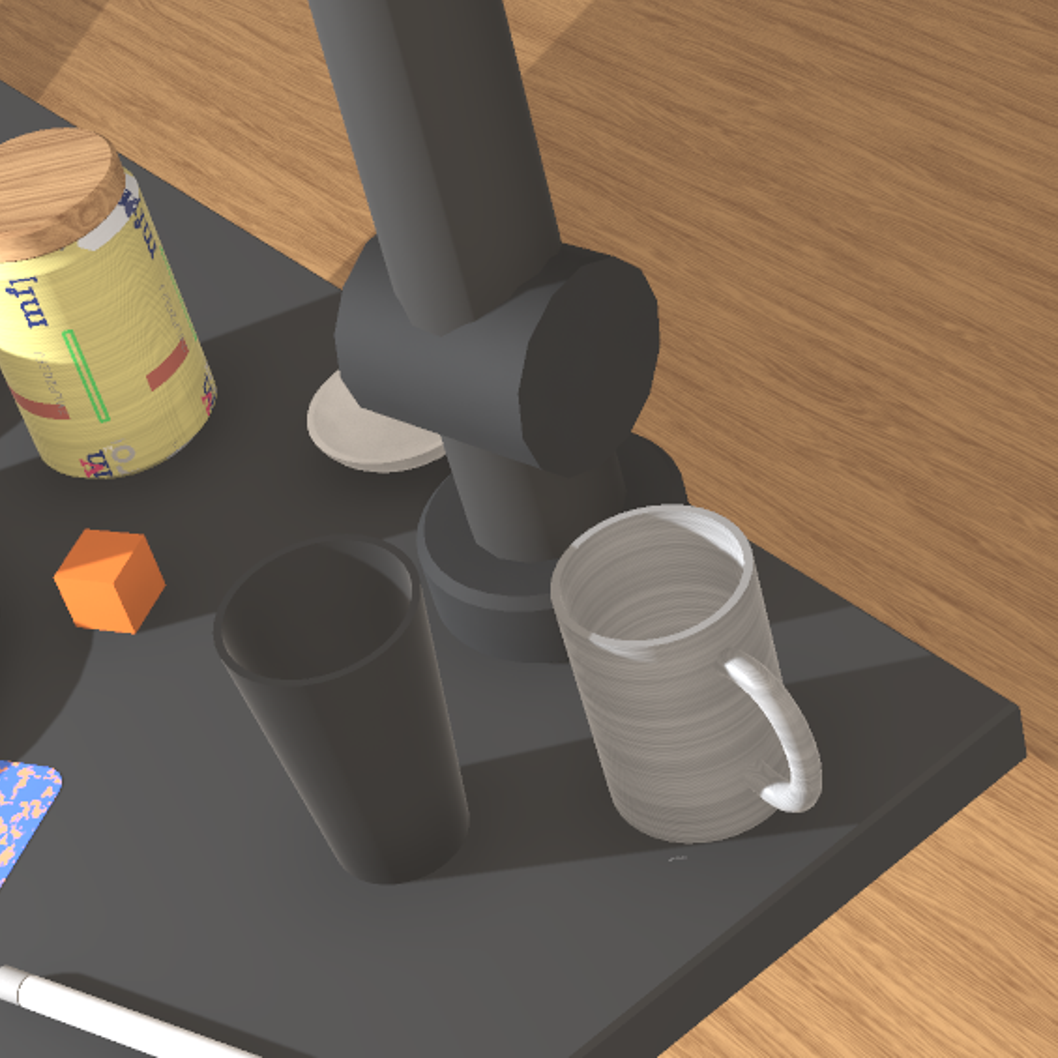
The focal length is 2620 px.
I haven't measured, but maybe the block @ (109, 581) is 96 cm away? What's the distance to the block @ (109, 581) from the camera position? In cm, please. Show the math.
Physical size ≈ 4.6 cm
Edge pixels: (55, 575), (163, 586)
Apparent size = √((163 - 55)² + (586 - 575)²) = 109 px
Depth = focal length × physical size / apparent size = 2620 × 4.6 / 109 = 110.6 cm
